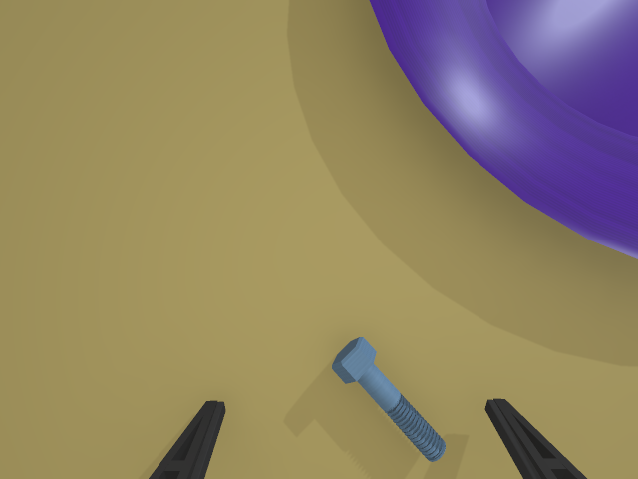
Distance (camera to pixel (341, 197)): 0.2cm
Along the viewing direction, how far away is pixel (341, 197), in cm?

0.2cm can't be right. It looks like about 11.4cm.

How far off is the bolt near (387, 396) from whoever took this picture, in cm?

9.3cm

